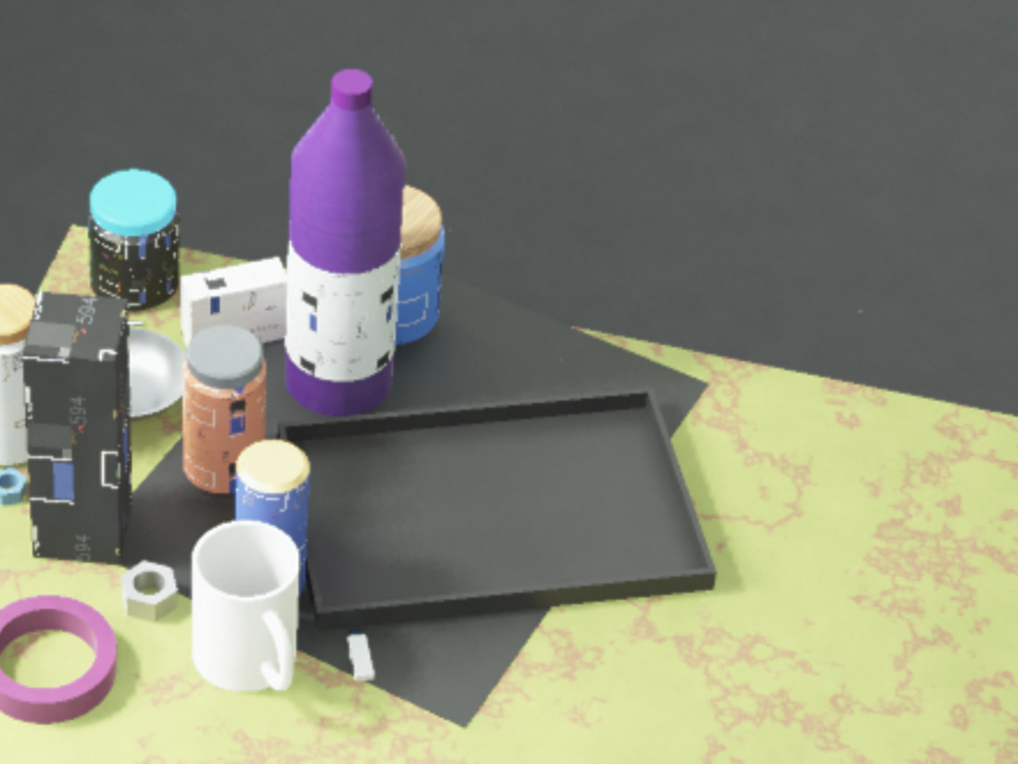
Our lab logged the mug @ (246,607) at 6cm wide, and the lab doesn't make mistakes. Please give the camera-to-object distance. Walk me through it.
Actual size = 6.0 cm, as given
Opposite edges: (193, 606), (297, 606)
Apparent size = 297 - 193 = 104 px
Focal length ~ 3000 px
Distance from the camera = focal length * actual size / apparent size = 3000 * 6.0 / 104 = 173.1 cm
